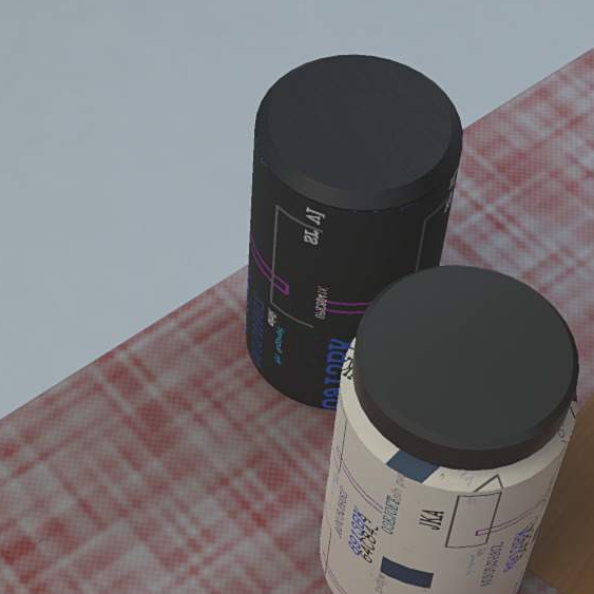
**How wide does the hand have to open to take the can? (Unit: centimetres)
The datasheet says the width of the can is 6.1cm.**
6.1cm wide.

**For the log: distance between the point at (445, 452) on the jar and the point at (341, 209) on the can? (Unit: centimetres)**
I get 8.8cm.

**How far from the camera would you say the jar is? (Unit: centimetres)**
The depth is 44.2cm.

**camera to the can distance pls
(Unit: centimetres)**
49.7cm from the camera.

